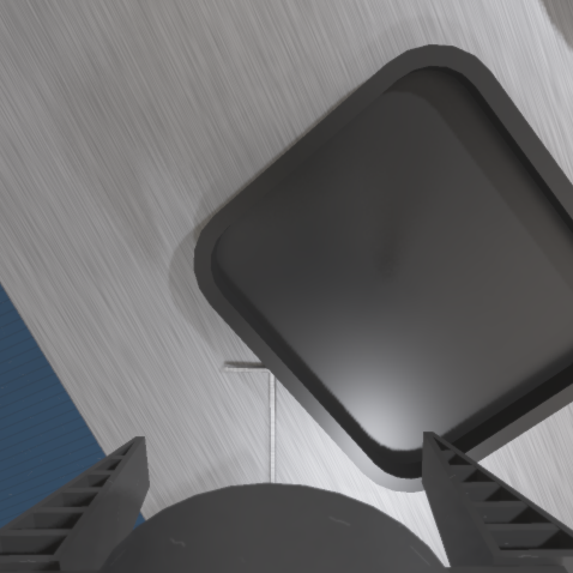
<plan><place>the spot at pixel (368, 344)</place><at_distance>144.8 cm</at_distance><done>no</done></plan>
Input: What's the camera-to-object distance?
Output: I'd say 21.3 cm.
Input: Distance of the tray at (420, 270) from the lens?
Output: Estimated at 20.4 cm.
